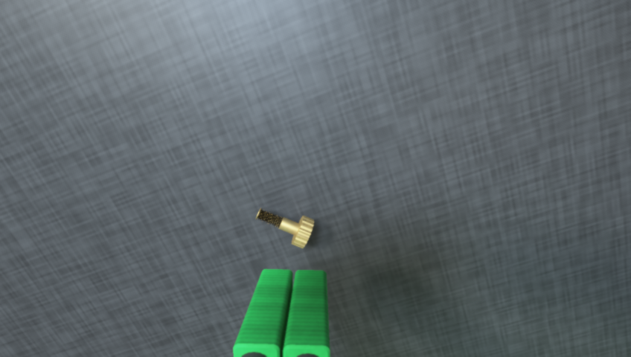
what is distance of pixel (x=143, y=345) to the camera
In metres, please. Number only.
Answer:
0.156
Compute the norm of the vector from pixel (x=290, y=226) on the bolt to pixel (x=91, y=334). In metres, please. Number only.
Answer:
0.135
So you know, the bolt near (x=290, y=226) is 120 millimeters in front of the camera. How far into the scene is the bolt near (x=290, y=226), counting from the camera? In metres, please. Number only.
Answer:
0.12
